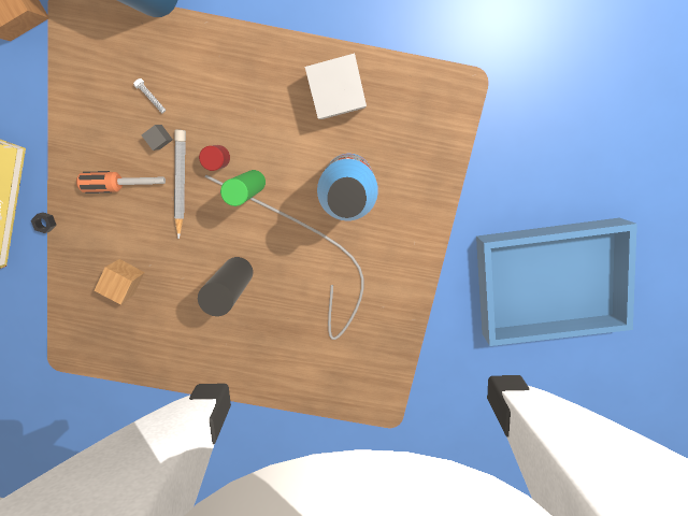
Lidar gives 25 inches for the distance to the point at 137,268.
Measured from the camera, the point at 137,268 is 25 inches away.
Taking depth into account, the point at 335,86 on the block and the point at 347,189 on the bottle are 6.1 inches apart.
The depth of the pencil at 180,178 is 23.1 inches.
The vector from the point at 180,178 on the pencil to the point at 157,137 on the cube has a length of 2.2 inches.
